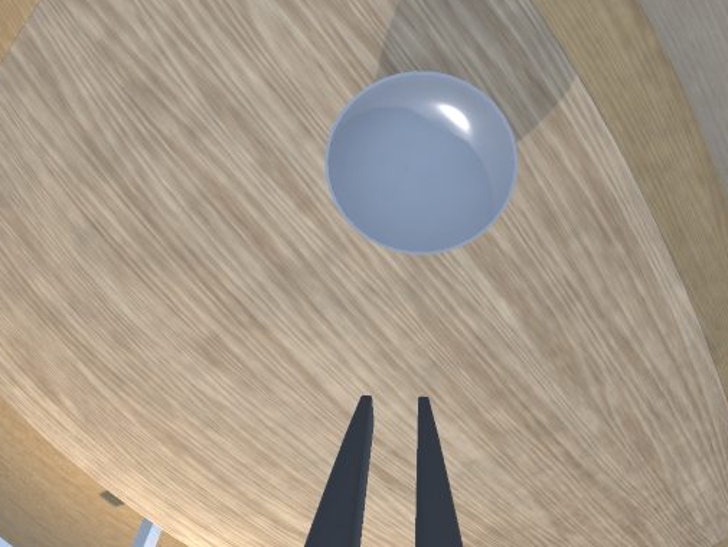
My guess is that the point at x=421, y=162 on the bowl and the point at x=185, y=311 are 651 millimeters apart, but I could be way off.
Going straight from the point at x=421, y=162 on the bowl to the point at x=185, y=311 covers 346 millimeters.
